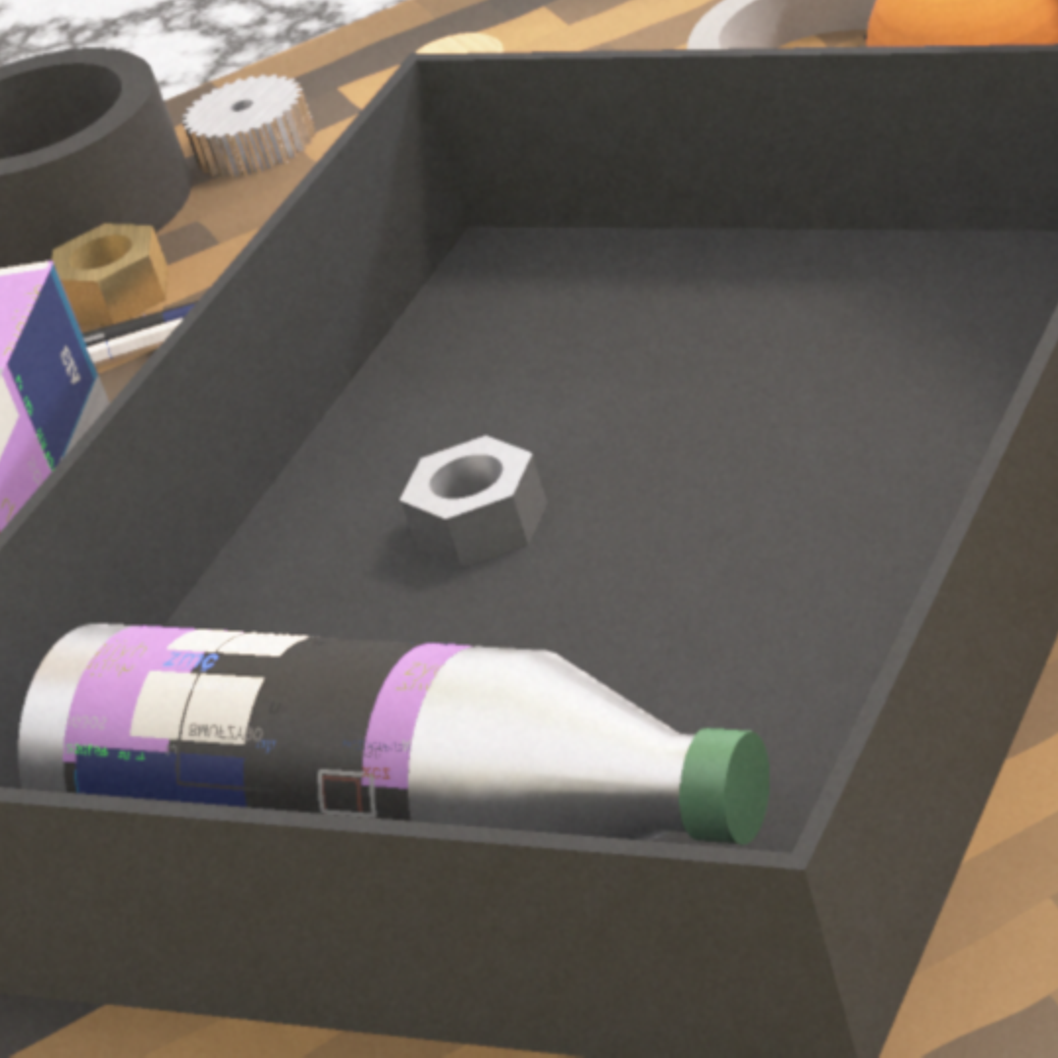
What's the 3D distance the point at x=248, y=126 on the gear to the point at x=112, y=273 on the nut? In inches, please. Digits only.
4.3

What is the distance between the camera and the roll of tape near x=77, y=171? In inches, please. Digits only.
47.5

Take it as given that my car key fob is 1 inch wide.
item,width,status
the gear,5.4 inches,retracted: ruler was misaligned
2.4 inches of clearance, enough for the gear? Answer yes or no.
yes

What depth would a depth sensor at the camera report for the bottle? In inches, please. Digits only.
33.1

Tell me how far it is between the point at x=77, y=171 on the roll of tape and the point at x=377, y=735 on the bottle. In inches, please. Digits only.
17.5

